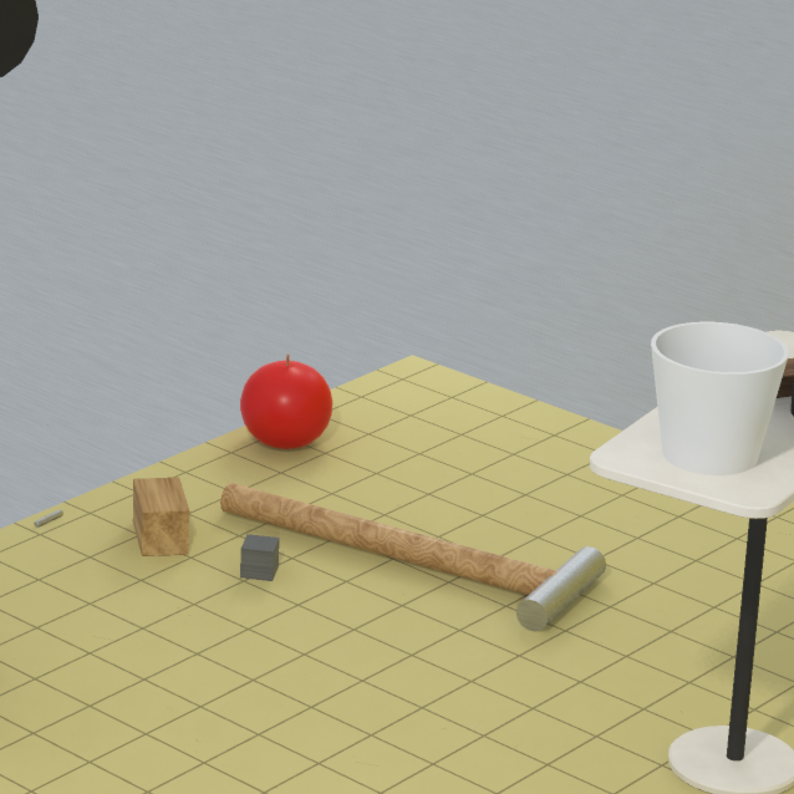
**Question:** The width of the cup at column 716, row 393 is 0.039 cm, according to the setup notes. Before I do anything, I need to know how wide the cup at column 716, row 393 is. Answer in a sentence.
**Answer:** 0.039 cm can't be right. It looks like about 7 cm.

